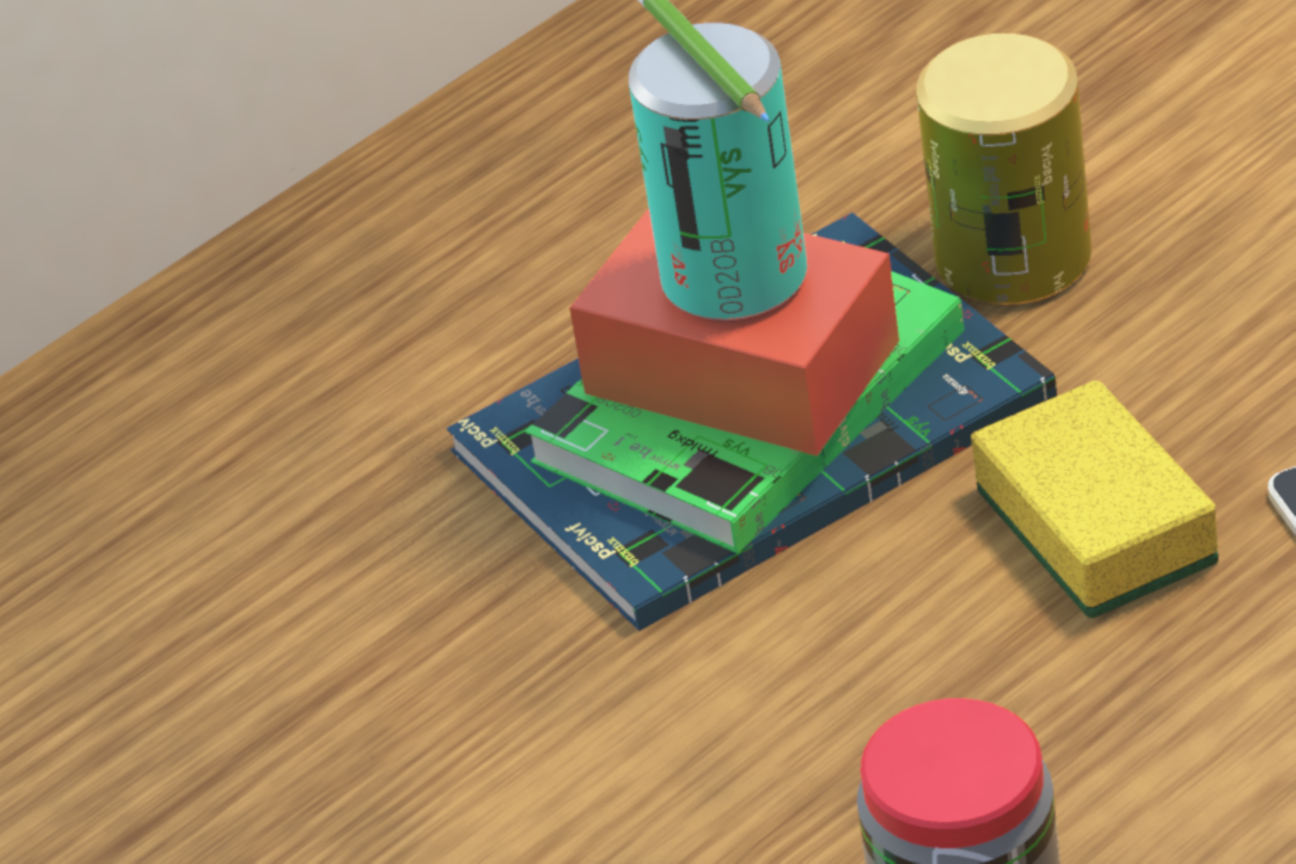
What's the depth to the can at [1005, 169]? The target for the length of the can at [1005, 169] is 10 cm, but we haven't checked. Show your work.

True span ≈ 12.7 cm
Opposite edges: (992, 34), (1015, 304)
Span in pixels = √((1015 - 992)² + (304 - 34)²) = 271 px
Focal length ≈ 4670 px
Distance from the camera = focal length · true span / span in pixels = 4670 · 12.7 / 271 = 218.9 cm
